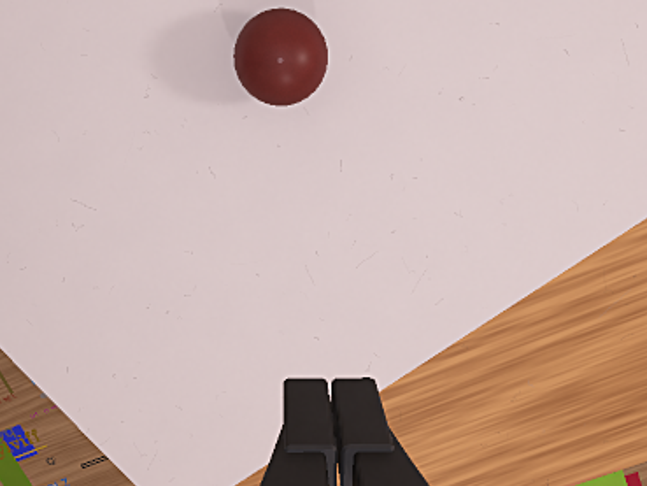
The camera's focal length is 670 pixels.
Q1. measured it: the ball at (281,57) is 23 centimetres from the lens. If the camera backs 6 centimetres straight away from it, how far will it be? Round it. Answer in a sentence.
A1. Going by the figure you gave, it's 29 centimetres.

